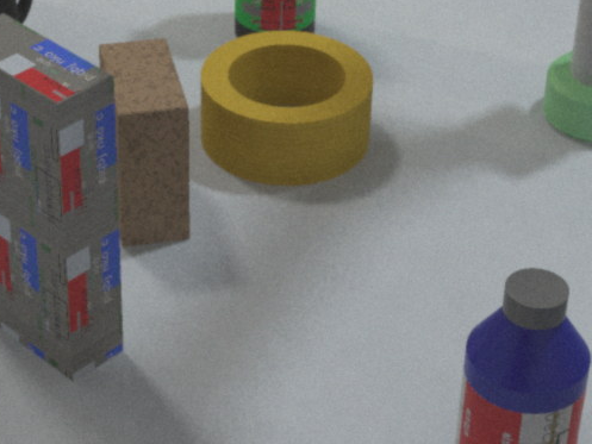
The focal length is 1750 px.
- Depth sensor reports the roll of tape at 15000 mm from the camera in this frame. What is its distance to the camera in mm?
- 15000 mm can't be right. It looks like about 1083 mm.
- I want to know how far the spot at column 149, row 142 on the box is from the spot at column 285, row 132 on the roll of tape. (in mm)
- 107 mm
